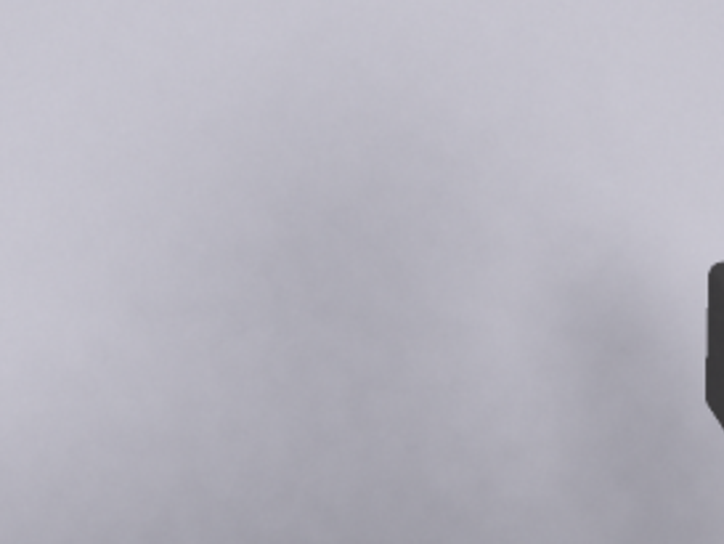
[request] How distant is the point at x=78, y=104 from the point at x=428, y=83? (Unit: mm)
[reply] 71 mm
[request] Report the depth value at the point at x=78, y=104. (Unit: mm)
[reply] 235 mm
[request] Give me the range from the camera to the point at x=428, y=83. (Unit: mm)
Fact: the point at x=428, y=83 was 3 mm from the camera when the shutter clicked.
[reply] That 3 mm doesn't fit this picture. I'd estimate 230 mm.
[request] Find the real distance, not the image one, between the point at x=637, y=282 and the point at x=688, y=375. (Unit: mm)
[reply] 19 mm
